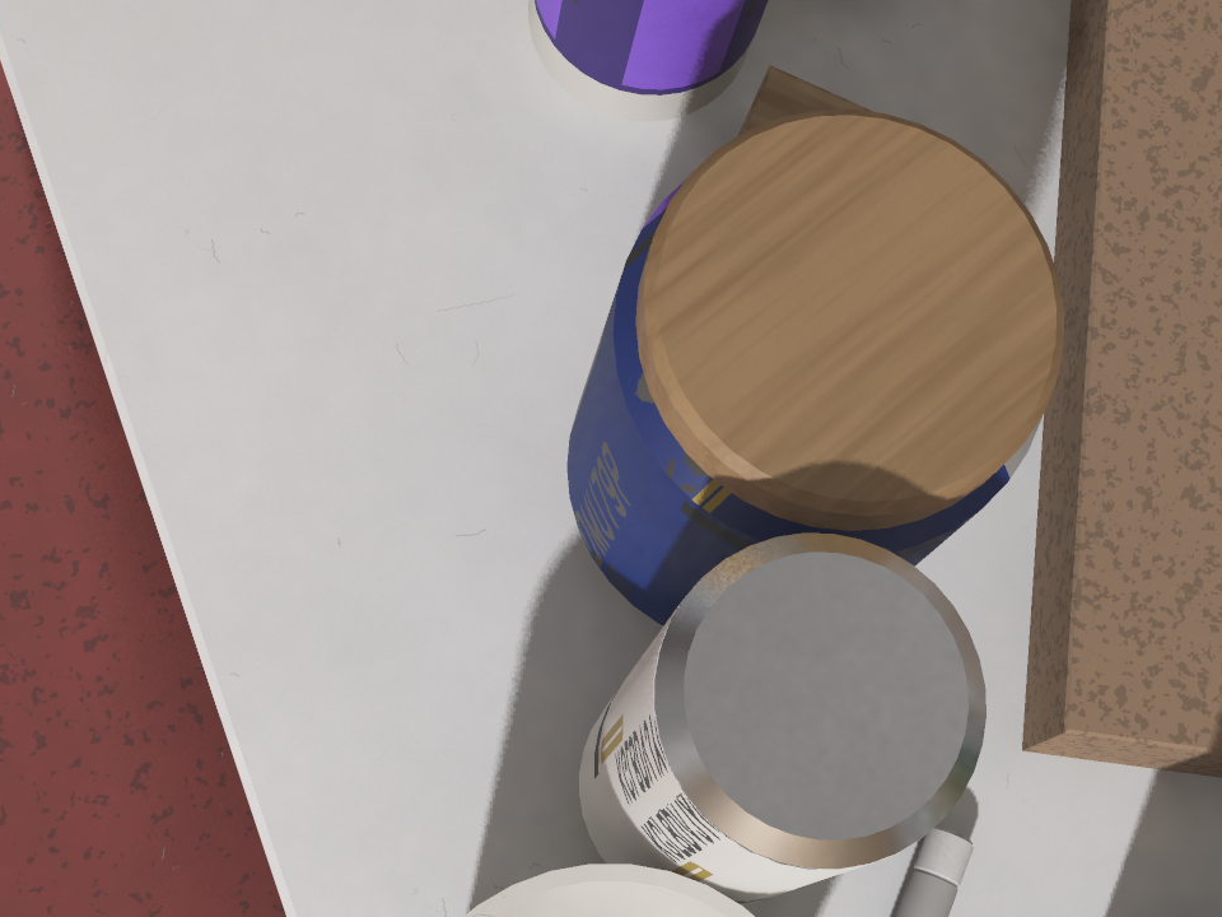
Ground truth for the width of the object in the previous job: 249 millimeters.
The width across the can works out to 51 millimeters.
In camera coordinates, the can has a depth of 330 millimeters.
